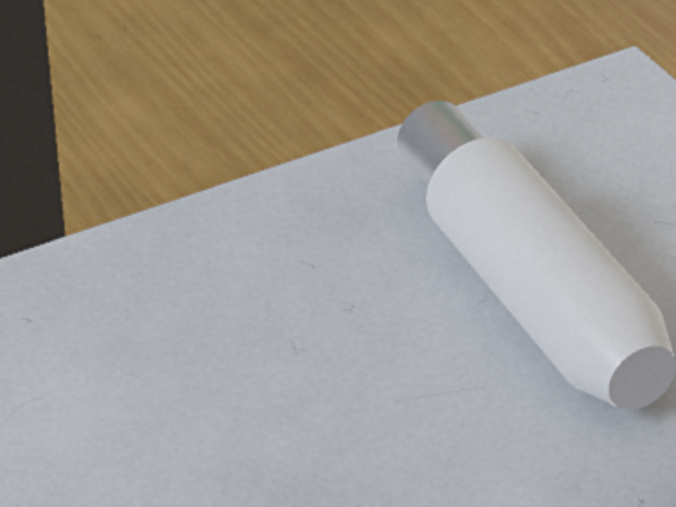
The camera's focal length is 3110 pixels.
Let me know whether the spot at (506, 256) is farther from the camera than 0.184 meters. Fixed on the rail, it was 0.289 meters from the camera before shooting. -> Yes
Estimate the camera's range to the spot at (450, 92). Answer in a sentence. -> It's 1.343 meters away.
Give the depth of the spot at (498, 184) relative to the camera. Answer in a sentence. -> The camera is 0.294 meters from the spot at (498, 184).
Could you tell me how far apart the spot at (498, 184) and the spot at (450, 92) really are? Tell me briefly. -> Straight line: 1.051 meters.
